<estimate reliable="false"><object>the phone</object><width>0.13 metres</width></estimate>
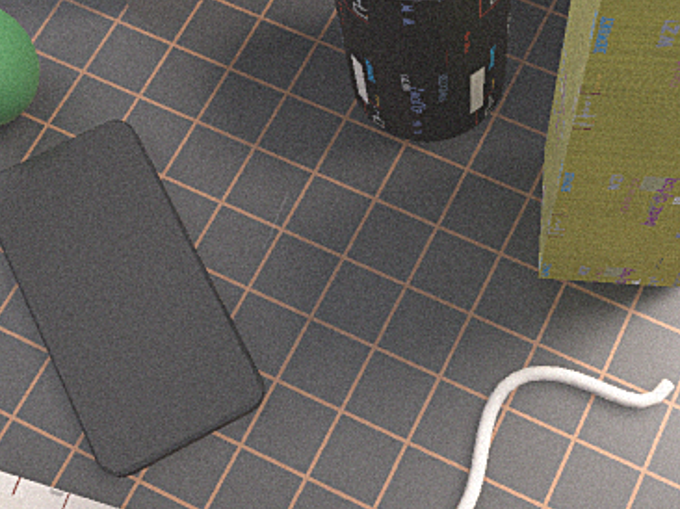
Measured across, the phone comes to 0.08 metres.
